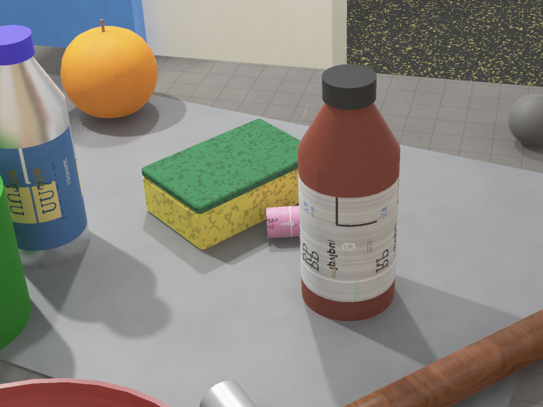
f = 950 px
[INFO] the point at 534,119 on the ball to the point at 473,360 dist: 27.5 centimetres
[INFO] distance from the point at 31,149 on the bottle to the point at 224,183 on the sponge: 13.2 centimetres
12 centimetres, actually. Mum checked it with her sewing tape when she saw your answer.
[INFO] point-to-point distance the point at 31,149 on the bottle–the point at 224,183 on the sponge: 12 centimetres
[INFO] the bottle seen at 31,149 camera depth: 53.5 centimetres
